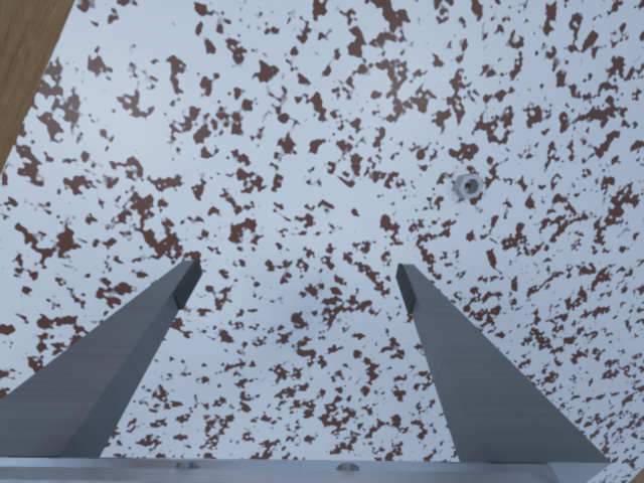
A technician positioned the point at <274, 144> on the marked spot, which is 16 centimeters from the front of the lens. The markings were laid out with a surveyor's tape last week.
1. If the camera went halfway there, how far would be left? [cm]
8 centimetres.
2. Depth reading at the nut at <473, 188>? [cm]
17.9 centimetres.
